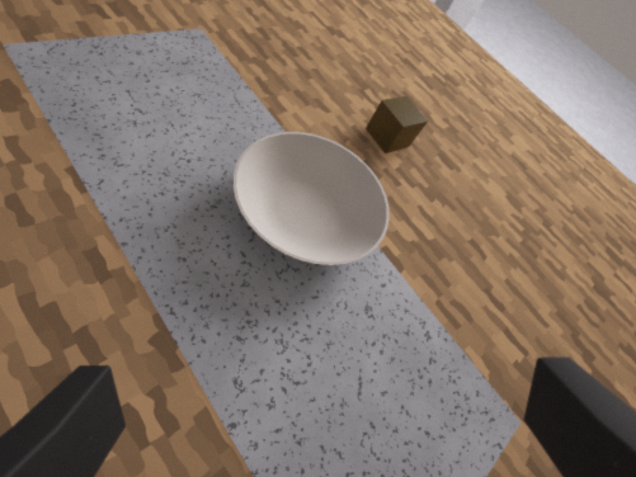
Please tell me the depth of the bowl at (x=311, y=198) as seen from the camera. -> 40.9 cm
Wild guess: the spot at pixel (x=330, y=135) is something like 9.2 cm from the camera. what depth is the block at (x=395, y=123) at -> 47.1 cm
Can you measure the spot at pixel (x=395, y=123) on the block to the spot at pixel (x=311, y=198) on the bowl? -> 16.6 cm
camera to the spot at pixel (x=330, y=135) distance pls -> 48.5 cm
